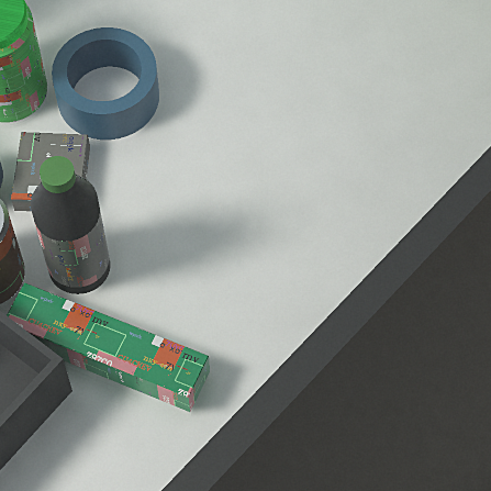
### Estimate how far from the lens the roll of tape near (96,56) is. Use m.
approx. 1.49 m

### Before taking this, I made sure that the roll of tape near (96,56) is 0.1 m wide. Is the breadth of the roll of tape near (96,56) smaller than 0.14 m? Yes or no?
yes

